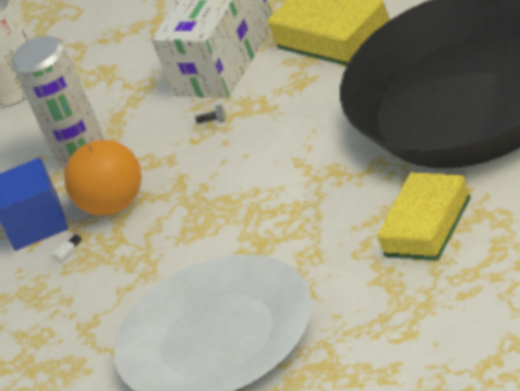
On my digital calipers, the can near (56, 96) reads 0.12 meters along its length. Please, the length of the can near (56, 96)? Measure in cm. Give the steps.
Physical span ≈ 12.0 cm (as stated)
Answer: 12.0 cm
